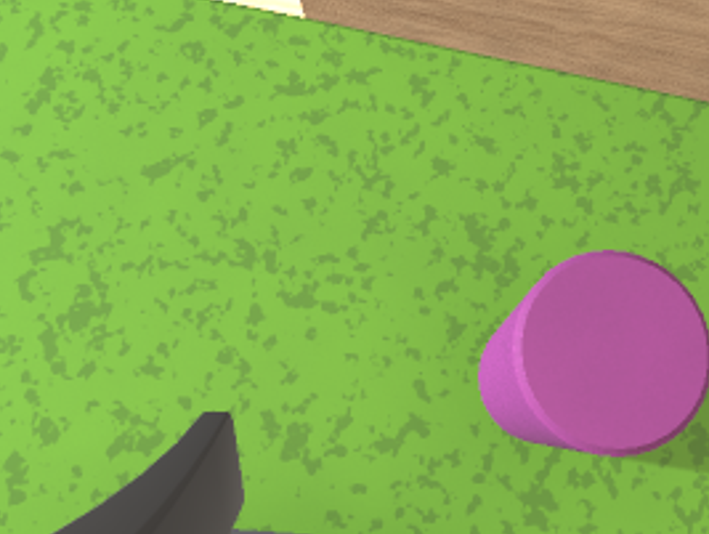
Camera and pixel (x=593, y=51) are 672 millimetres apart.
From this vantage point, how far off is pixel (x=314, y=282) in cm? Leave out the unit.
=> 20.5
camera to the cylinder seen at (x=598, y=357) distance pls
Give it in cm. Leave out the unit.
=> 11.8
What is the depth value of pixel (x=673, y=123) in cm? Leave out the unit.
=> 20.4
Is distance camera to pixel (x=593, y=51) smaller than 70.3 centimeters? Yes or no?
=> Yes.
